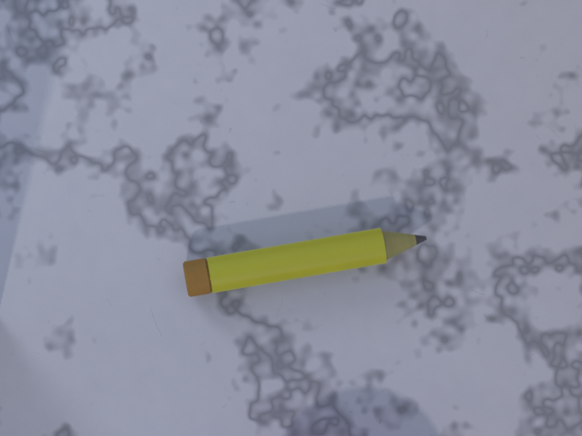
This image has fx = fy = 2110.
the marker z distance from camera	101 cm
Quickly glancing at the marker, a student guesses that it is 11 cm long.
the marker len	12 cm
